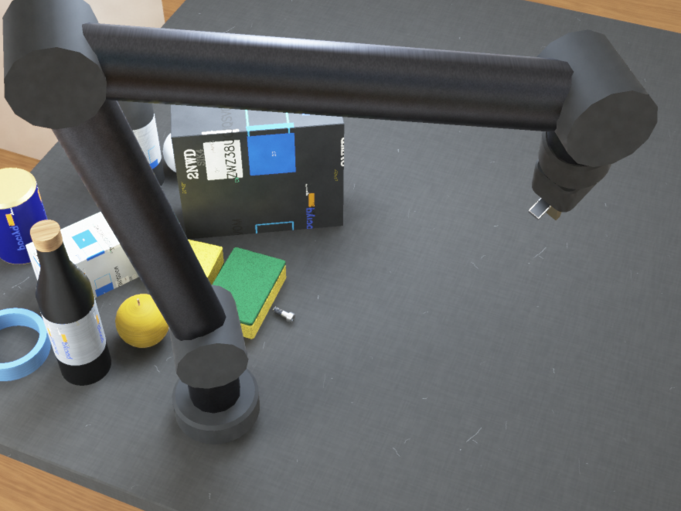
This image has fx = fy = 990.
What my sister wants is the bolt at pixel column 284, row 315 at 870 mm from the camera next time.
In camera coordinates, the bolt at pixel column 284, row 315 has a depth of 1221 mm.
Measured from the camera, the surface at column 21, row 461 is 1117 mm away.
